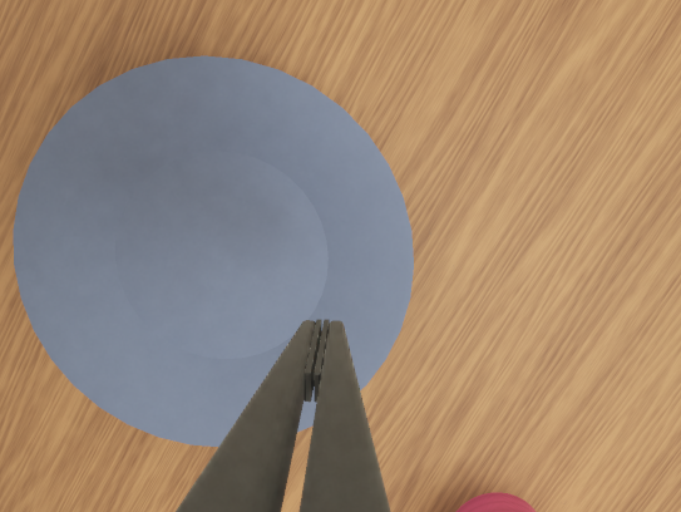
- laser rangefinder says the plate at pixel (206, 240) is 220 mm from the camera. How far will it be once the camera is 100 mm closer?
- 120 mm
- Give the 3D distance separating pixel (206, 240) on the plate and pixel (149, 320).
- 45 mm
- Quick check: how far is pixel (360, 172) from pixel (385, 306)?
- 57 mm
